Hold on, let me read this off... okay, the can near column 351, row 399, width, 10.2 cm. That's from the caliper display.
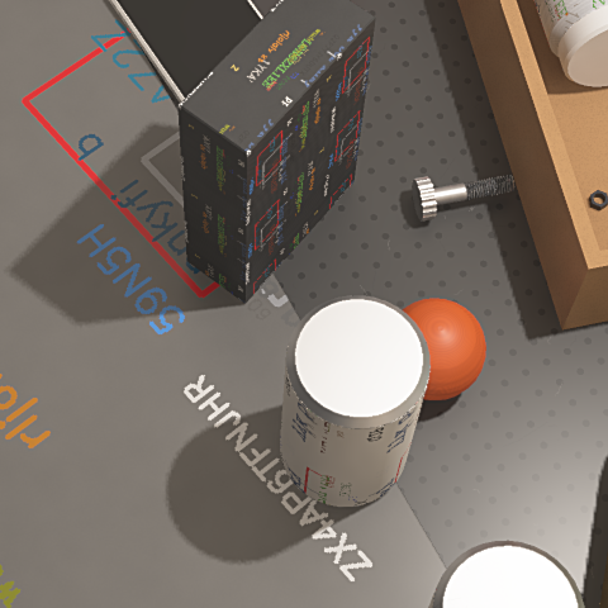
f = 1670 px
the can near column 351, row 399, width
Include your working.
True span = 10.2 cm (as stated)
Answer: 10.2 cm
